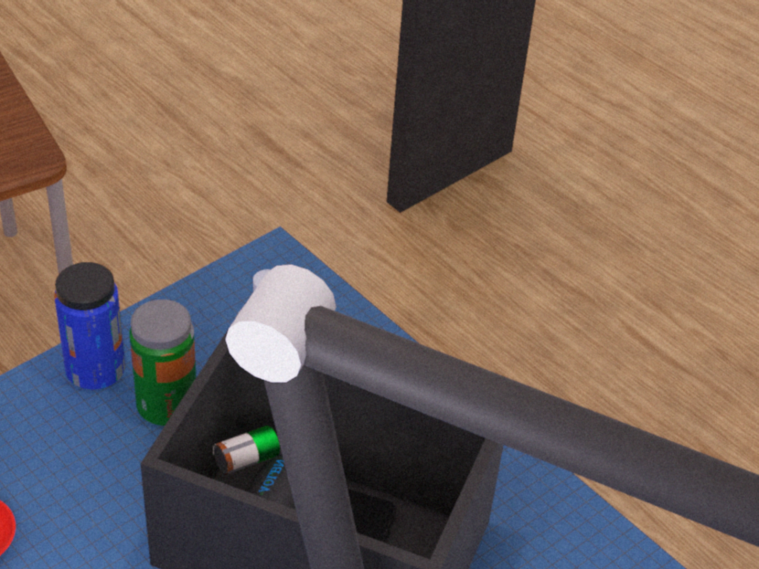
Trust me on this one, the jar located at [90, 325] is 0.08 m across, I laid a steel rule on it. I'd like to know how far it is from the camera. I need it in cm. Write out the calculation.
Physical span ≈ 8.0 cm (as stated)
Edges: (59, 329), (120, 321)
Span in pixels = √((120 − 59)² + (329 − 321)²) = 62 px
Focal length ≈ 1440 px
Depth = focal length × physical span ÷ span in pixels = 1440 × 8.0 ÷ 62 = 185.8 cm
